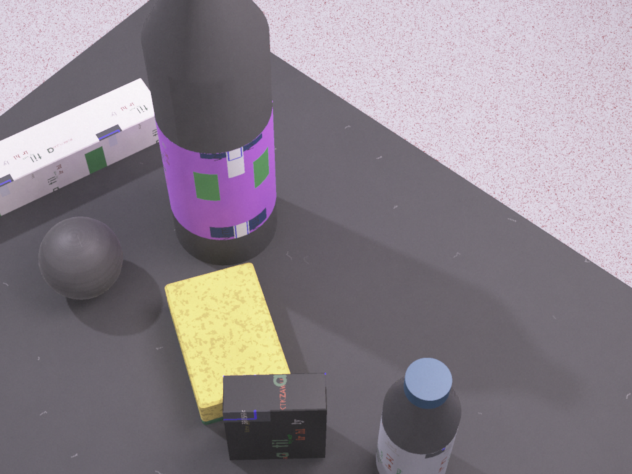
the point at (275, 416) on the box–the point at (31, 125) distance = 402 millimeters.
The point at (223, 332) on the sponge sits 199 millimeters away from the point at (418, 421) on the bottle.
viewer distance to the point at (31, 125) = 1011 millimeters.
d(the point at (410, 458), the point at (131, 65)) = 492 millimeters.
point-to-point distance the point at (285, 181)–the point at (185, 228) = 117 millimeters.
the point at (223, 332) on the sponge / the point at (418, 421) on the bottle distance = 199 millimeters.
